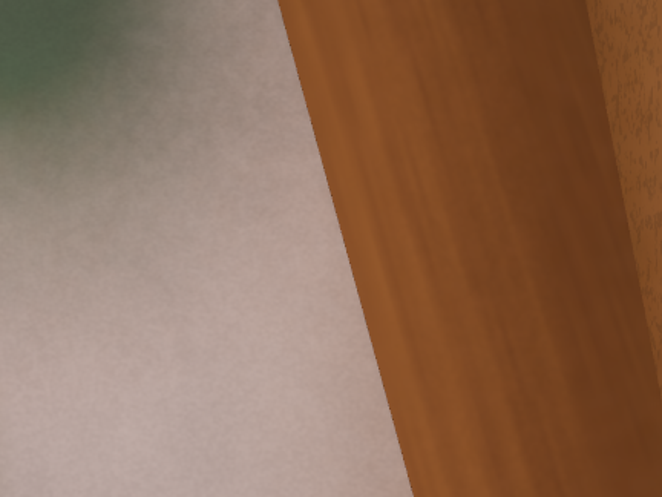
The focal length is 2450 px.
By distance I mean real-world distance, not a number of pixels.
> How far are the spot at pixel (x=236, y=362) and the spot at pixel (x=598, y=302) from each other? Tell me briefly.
About 1.9 in.
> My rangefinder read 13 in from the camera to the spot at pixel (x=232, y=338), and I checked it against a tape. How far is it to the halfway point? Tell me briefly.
That comes to 6.5 in.
